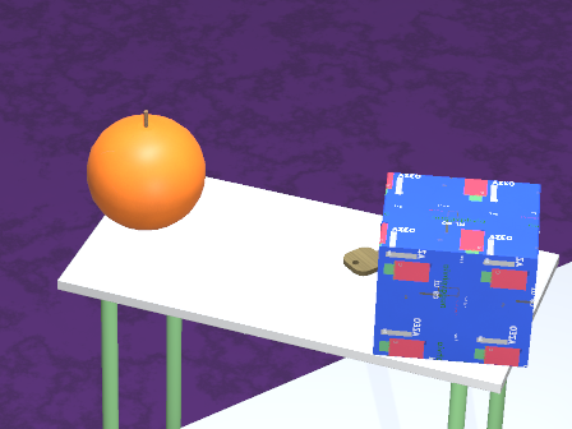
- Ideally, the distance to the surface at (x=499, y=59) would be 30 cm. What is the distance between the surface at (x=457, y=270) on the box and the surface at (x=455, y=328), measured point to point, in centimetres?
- 4 cm.
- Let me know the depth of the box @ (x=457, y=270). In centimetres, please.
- 136 cm.
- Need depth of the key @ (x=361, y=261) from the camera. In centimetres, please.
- 146 cm.
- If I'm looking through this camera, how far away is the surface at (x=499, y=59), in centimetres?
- 331 cm.
